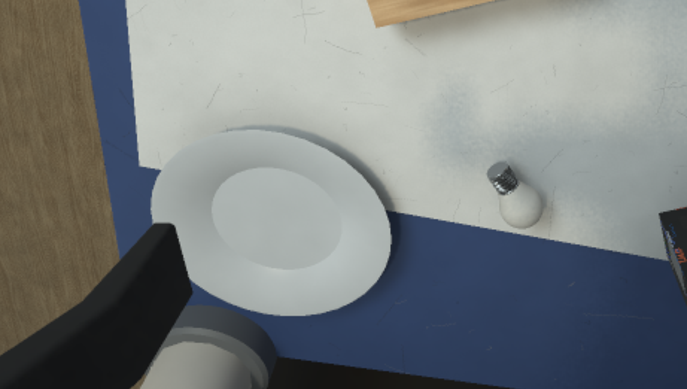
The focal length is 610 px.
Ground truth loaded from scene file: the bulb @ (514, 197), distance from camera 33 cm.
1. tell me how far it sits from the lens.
33 cm
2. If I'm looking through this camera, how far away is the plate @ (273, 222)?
39.4 cm
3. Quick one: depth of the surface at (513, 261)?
38.8 cm
